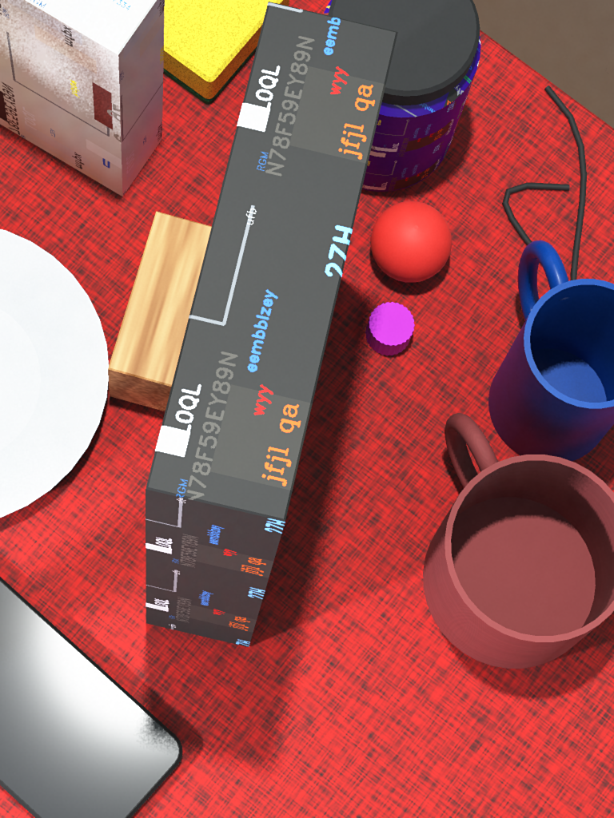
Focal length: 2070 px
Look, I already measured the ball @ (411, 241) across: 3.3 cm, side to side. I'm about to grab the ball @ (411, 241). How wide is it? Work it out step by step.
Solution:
Real size: about 3.3 cm, as given
There's nothing to calculate: the width is 3.3 cm.
